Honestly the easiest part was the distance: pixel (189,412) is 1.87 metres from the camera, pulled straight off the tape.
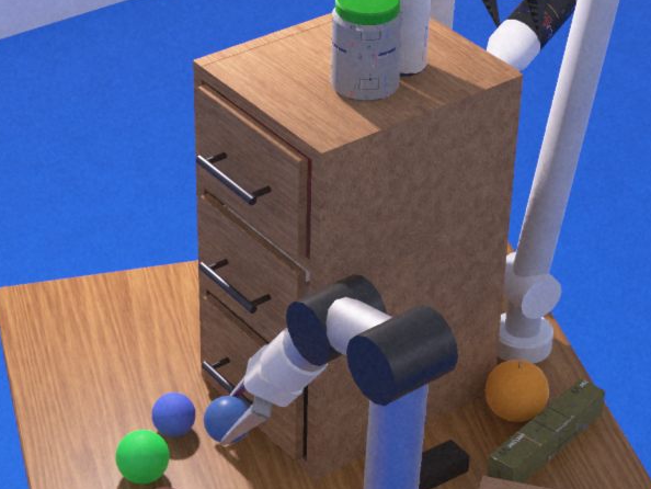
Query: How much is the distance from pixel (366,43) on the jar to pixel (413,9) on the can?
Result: Measured point to point, pixel (366,43) on the jar and pixel (413,9) on the can are 0.07 metres apart.
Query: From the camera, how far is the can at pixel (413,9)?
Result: Measured from the camera, the can at pixel (413,9) is 1.69 metres away.
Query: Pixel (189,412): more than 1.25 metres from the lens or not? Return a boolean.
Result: True
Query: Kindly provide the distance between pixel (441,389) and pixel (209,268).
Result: Measured in 3D, the distance from pixel (441,389) to pixel (209,268) is 0.29 metres.
